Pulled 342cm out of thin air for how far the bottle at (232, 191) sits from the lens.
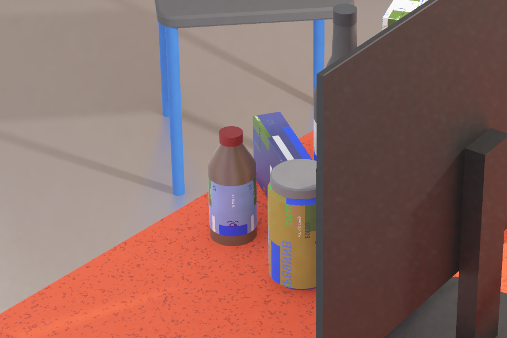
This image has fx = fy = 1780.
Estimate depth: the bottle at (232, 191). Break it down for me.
Actual span ≈ 6.0 cm
Edge pixels: (208, 186), (256, 185)
Apparent span = √((256 - 208)² + (186 - 185)²) = 48 px
Distance = focal length · actual span / apparent span = 1780 · 6.0 / 48 = 222.5 cm
